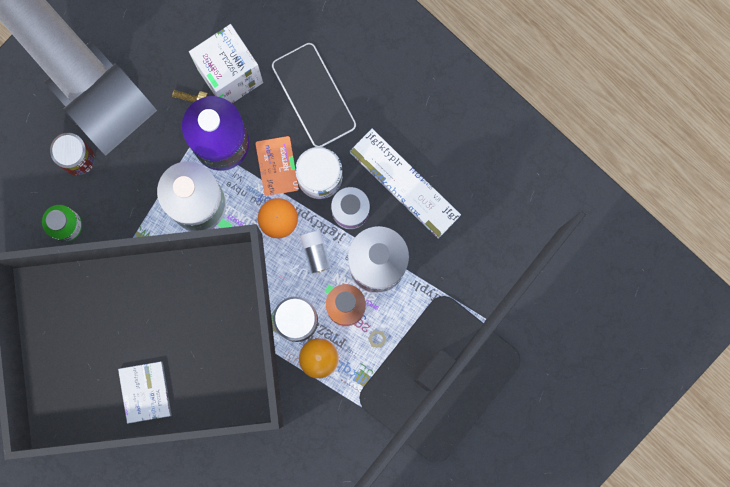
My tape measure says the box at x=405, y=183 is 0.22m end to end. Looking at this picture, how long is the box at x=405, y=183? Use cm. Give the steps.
Actual size = 22.0 cm (your figure)
No estimate is needed, so the answer is 22.0 cm.
